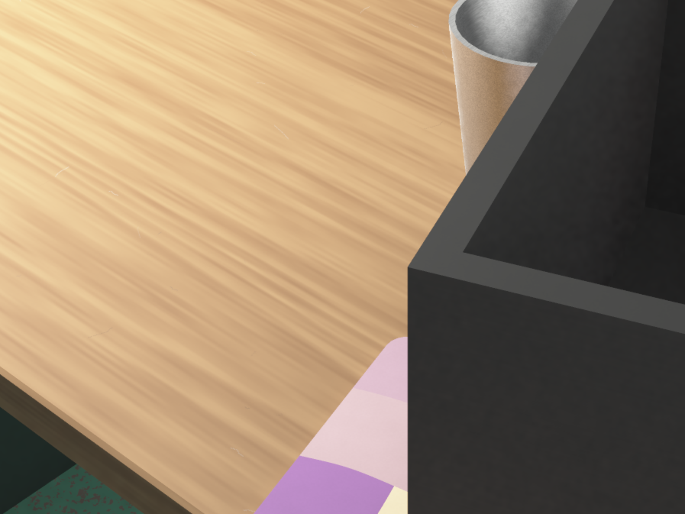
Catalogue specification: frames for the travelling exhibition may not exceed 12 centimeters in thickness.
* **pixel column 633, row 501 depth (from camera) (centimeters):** 48.2
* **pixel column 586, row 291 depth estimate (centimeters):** 45.3
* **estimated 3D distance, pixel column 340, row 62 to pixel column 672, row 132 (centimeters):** 22.9
